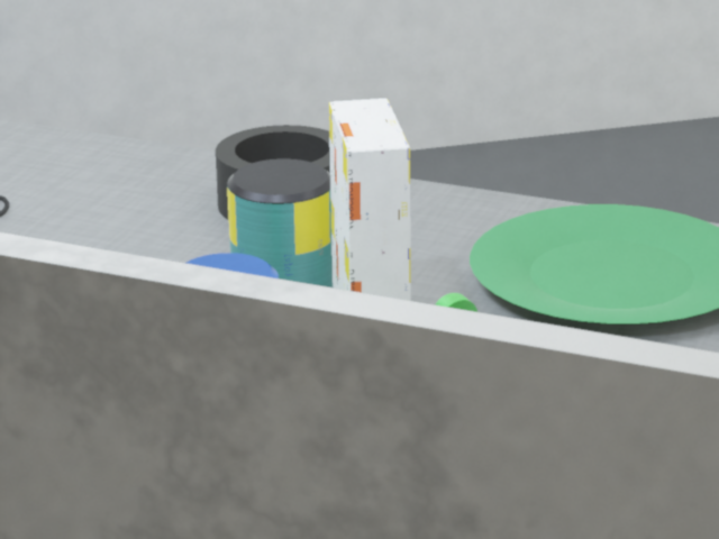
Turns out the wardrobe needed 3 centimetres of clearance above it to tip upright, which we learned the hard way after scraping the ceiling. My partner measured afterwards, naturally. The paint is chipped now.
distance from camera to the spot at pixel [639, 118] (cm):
414
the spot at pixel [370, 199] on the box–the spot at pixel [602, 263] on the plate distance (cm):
31
